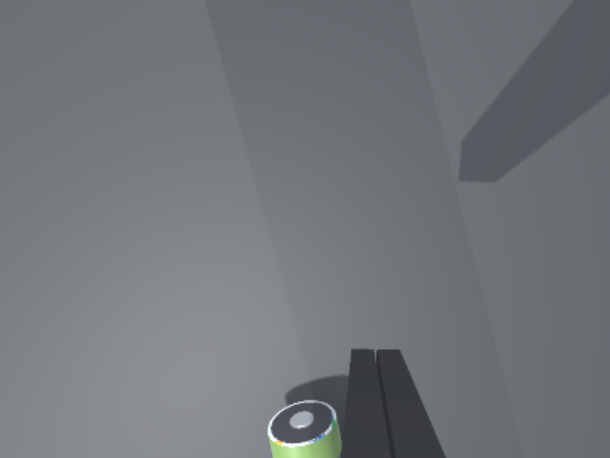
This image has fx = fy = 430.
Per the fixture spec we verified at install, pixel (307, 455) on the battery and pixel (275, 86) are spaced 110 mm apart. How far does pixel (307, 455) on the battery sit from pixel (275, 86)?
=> 110 mm
